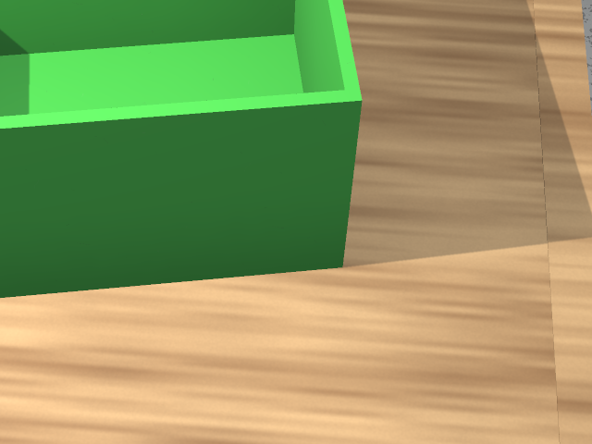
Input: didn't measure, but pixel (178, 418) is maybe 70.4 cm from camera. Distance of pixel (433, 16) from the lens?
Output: Roughly 38.5 cm.
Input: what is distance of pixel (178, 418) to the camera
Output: Roughly 30.5 cm.
